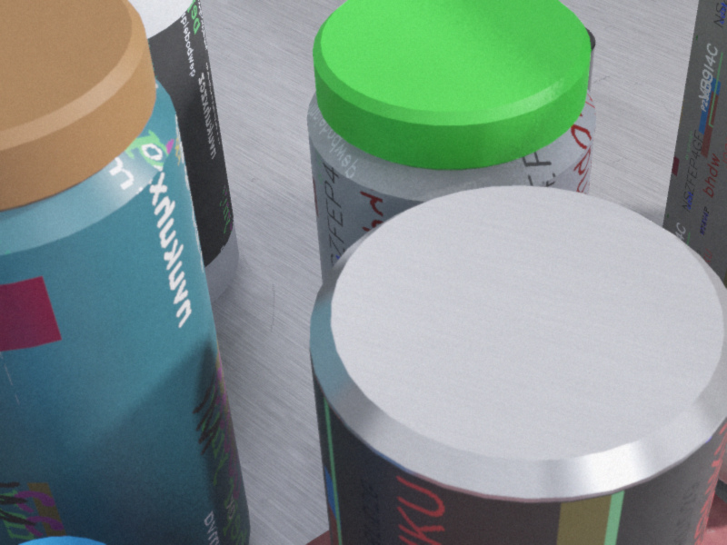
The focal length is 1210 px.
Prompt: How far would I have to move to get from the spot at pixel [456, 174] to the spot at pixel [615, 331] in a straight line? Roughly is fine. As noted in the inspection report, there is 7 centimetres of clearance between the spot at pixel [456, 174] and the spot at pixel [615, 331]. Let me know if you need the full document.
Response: I get 7 centimetres.

